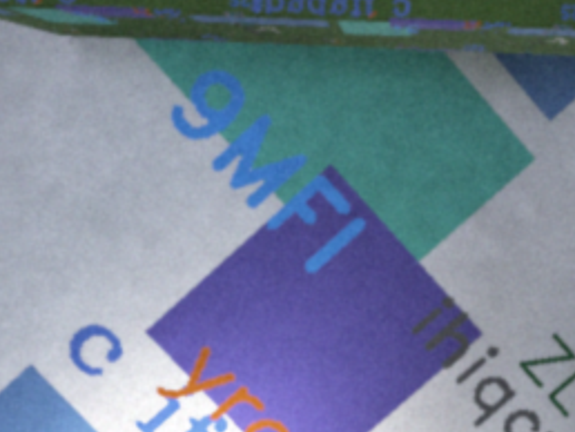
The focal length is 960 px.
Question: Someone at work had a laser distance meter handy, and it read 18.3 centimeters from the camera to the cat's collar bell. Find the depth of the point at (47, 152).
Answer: 32 centimeters

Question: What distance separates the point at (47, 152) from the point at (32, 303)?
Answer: 4.9 centimeters

